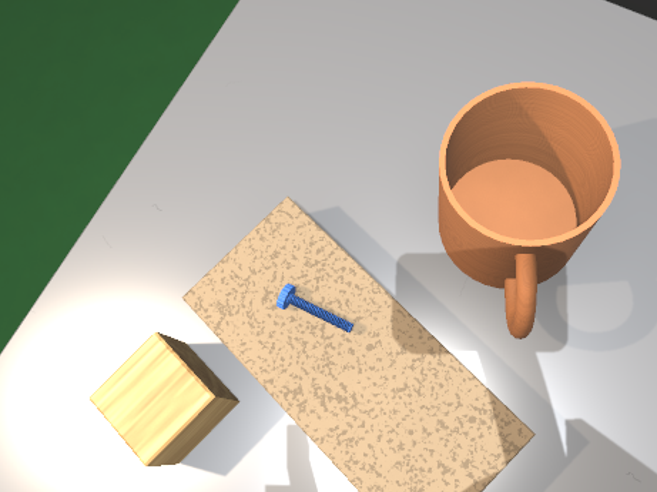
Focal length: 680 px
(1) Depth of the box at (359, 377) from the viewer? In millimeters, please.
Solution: Approximately 368 mm.
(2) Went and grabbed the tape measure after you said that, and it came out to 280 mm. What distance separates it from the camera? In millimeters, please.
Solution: No need to estimate: it's 280 mm.
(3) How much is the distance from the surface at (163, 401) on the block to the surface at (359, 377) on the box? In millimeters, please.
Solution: 81 mm
